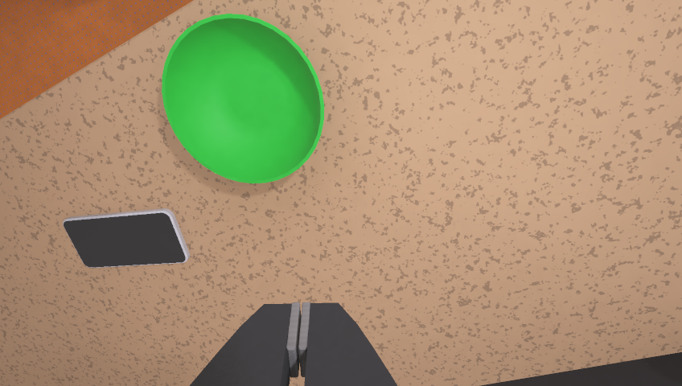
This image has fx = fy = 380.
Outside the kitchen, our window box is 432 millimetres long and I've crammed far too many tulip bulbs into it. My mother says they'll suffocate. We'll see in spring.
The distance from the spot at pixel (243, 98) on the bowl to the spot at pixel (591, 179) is 322 millimetres.
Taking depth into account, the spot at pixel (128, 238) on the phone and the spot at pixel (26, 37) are 1311 millimetres apart.
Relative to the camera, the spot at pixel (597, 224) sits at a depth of 357 millimetres.
